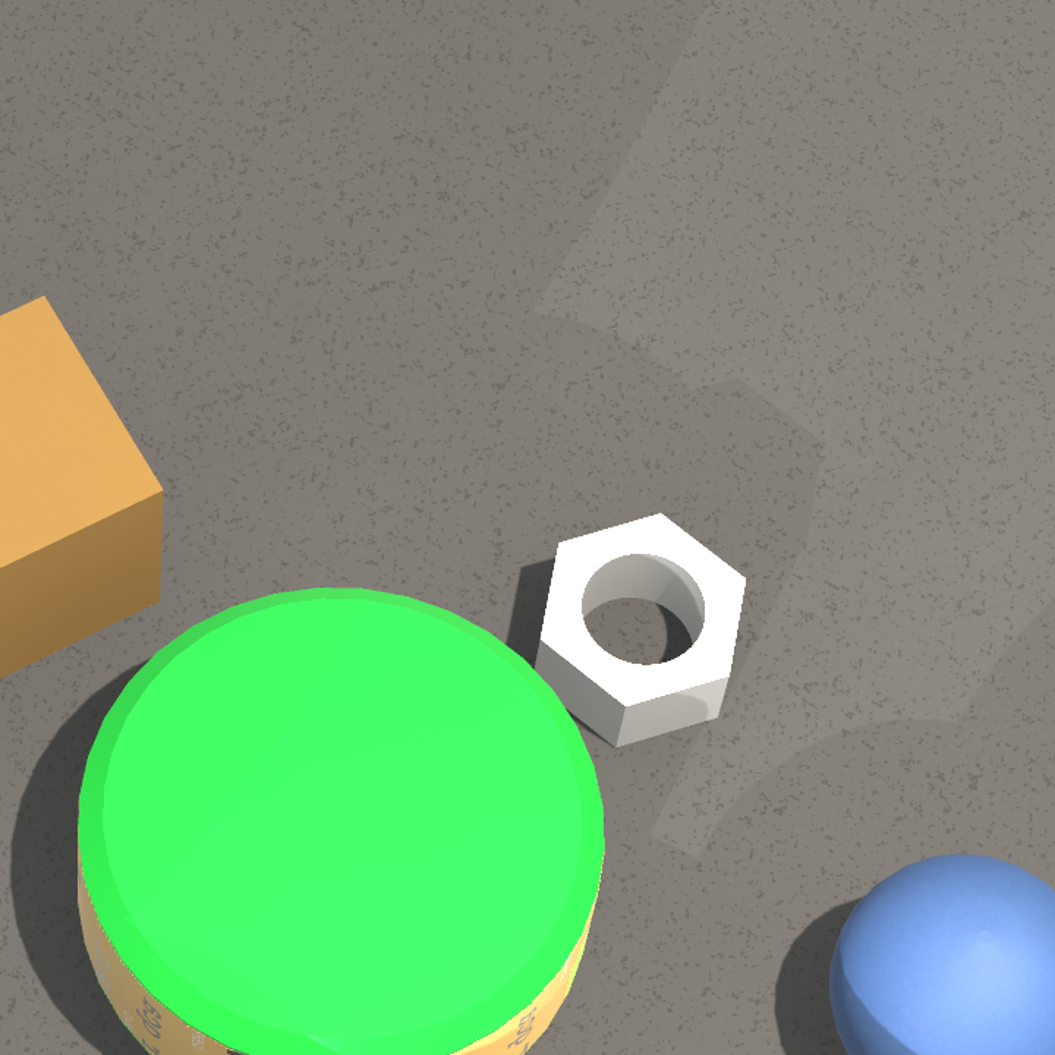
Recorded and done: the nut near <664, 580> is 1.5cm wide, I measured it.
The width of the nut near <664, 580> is 1.5cm.
